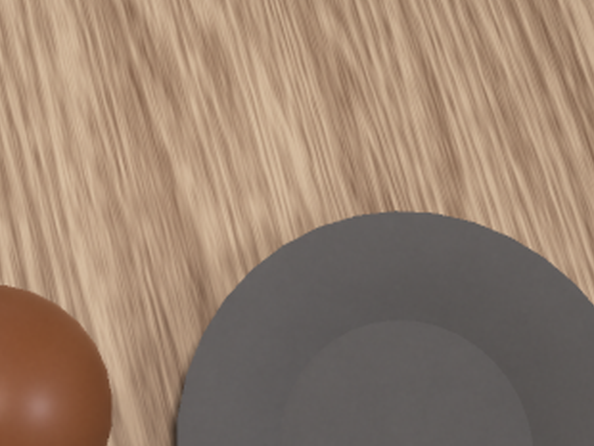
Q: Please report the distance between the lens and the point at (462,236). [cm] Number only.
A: 28.4
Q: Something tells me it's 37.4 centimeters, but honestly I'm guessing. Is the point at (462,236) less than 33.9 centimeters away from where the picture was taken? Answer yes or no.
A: Yes
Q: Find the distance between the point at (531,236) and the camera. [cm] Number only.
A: 30.7
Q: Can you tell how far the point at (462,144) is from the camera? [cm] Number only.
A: 31.3
